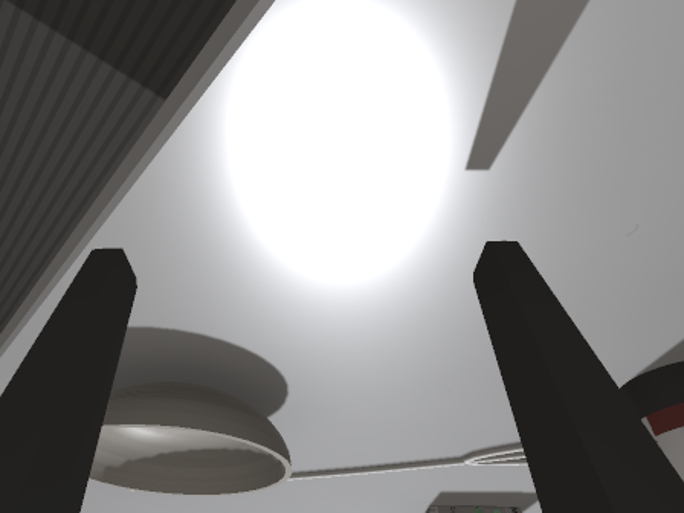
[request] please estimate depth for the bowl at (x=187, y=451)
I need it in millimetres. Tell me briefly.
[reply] In camera coordinates, the bowl at (x=187, y=451) has a depth of 252 mm.
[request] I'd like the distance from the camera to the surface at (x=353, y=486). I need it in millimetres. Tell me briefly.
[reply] The surface at (x=353, y=486) is at a depth of 356 mm.
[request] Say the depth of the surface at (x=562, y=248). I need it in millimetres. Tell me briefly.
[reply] The depth of the surface at (x=562, y=248) is 141 mm.
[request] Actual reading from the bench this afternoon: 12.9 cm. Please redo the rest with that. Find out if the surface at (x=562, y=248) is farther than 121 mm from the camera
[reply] Yes
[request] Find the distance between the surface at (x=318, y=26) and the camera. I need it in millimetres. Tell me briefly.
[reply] Relative to the camera, the surface at (x=318, y=26) sits at a depth of 77 mm.
